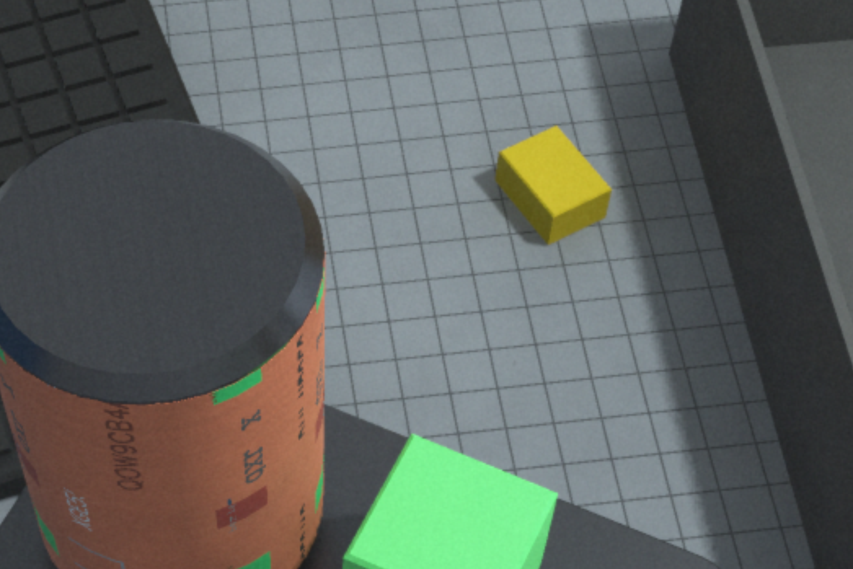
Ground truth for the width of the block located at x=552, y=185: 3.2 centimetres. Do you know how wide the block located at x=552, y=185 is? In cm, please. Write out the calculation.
Physical span ≈ 3.2 cm, as given
No estimate is needed, so the answer is 3.2 cm.
